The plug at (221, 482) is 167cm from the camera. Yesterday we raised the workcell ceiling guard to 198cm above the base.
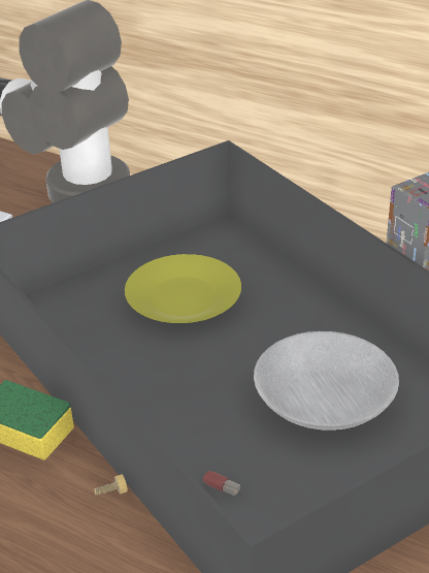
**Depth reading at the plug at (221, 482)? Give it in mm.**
1670 millimetres.

